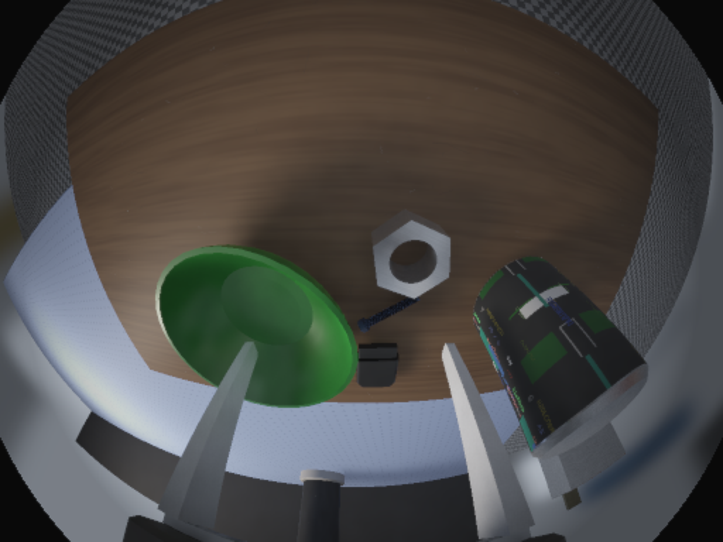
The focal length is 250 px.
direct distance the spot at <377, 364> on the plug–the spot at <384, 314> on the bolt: 2 inches.
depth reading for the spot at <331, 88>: 4 inches.
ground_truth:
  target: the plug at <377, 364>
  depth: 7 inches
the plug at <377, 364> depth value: 7 inches.
